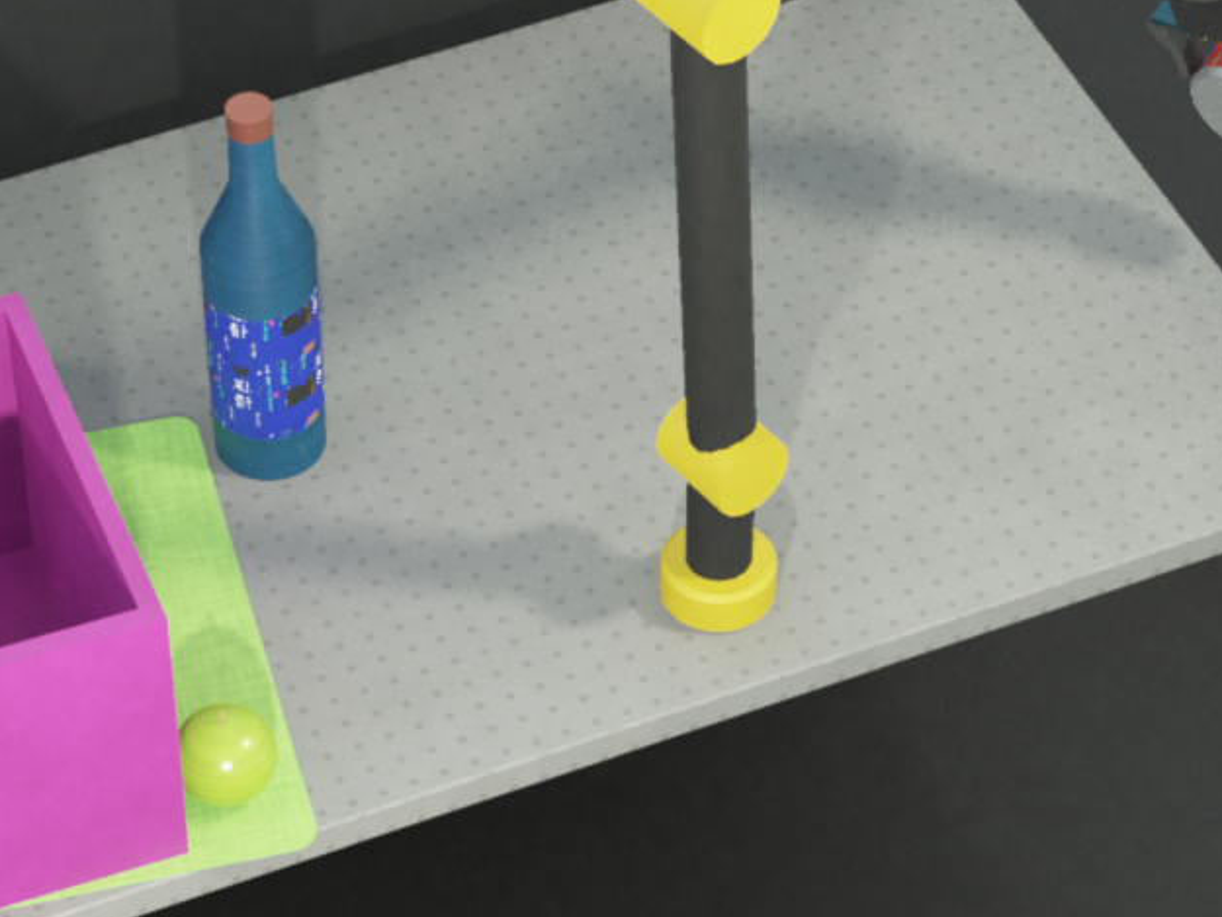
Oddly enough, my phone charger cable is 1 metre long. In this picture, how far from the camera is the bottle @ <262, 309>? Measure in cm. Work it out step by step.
Physical size ≈ 7.4 cm
Endpoints: (203, 289), (317, 283)
Apparent size = √((317 - 203)² + (289 - 283)²) = 114 px
Focal length ≈ 4930 px
Depth = focal length × physical size / apparent size = 4930 × 7.4 / 114 = 320.0 cm
